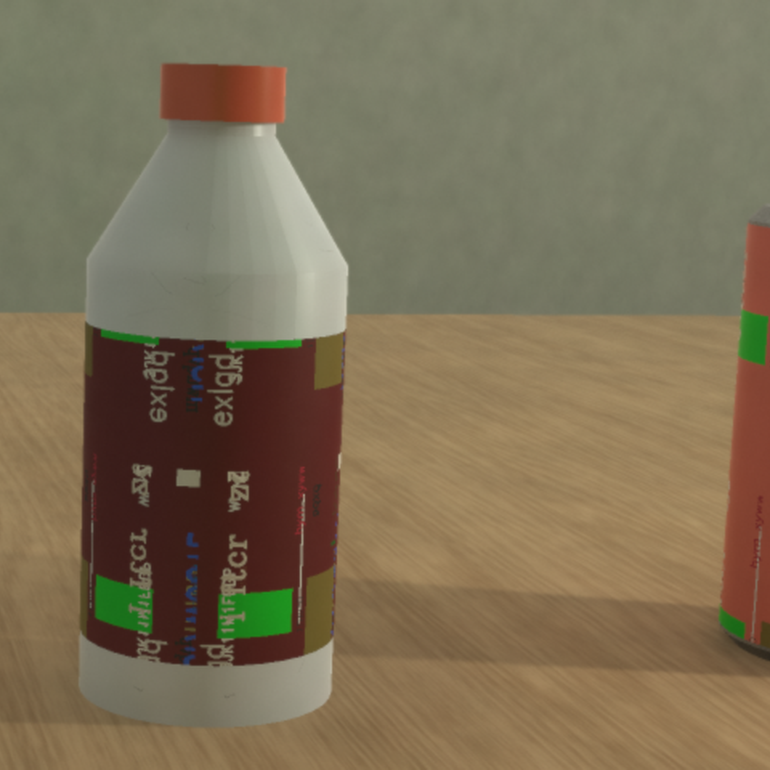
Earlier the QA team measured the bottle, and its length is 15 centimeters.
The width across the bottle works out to 6 centimeters.
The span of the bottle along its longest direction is 15 centimeters.
